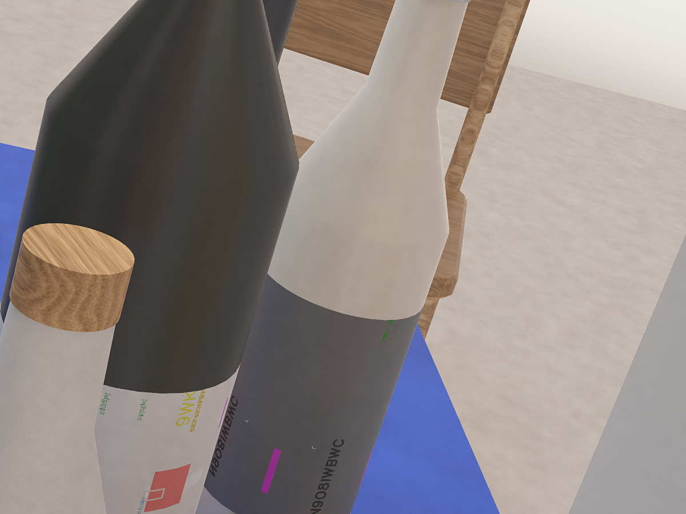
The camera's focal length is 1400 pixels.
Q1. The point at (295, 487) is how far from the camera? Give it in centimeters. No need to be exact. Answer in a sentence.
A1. The camera is 62 centimetres from the point at (295, 487).

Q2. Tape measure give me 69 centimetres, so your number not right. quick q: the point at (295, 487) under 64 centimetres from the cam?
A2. no

